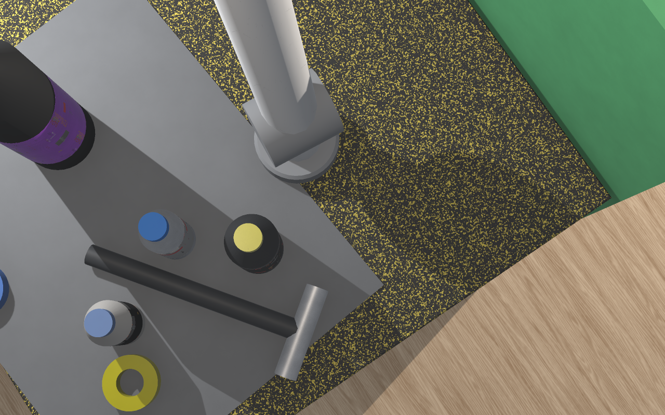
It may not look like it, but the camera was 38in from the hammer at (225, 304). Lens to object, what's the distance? 38in
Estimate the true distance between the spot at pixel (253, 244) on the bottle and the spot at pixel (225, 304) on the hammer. 4.9in
